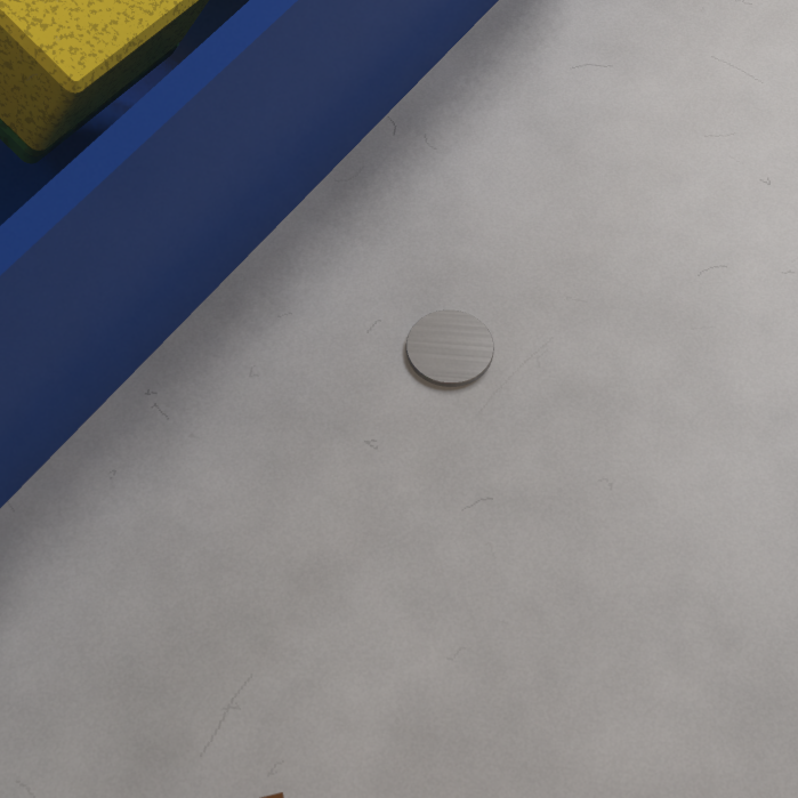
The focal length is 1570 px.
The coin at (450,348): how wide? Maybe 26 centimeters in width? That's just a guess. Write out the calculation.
Distance: about 41.0 cm
Edges: (406, 348), (493, 348)
Span in the image = 493 - 406 = 87 px
True span = distance * span in the image / focal length = 41.0 * 87 / 1570 = 2.3 cm
